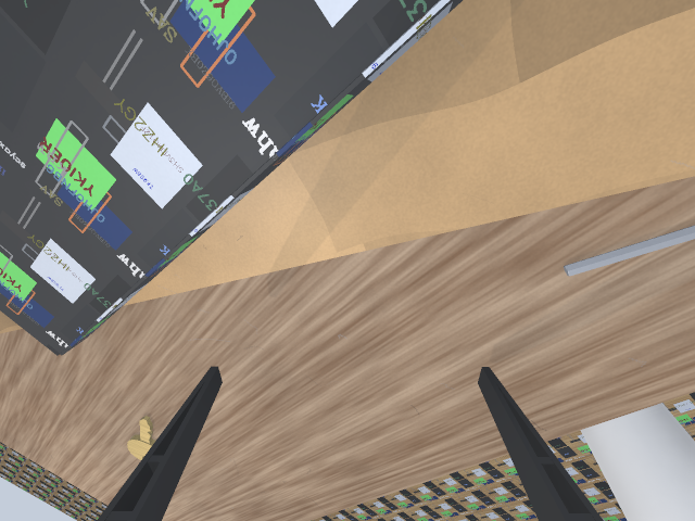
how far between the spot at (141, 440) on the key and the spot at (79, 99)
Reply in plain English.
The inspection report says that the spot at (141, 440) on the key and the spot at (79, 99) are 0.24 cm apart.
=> It looks closer to 17.9 cm, so I'd double-check that 0.24 cm.
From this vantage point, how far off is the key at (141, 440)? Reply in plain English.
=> Its depth is about 17 cm.
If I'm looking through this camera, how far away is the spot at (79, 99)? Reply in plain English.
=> 7.3 cm, roughly.
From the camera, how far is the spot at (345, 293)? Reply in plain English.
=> I'd say 10.1 cm.
